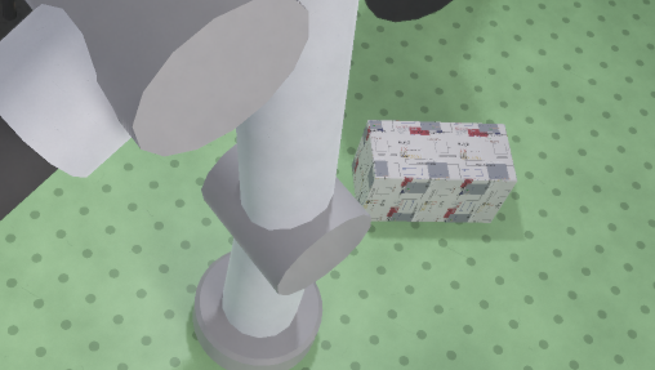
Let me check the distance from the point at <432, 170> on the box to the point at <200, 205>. 215 mm
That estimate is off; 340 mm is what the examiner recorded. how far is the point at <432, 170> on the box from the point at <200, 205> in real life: 340 mm
